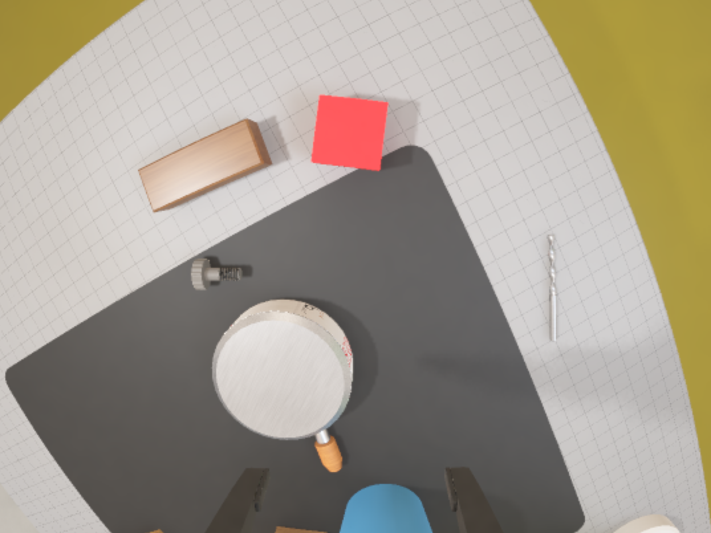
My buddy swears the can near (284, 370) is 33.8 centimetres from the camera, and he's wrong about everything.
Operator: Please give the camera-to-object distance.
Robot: about 26.7 centimetres
